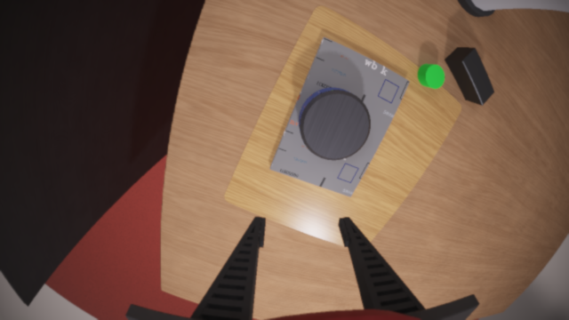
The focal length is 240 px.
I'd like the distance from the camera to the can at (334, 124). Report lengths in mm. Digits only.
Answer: 260
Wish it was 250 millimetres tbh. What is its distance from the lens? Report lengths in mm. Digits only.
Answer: 260
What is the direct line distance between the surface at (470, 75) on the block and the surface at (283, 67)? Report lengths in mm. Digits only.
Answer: 253
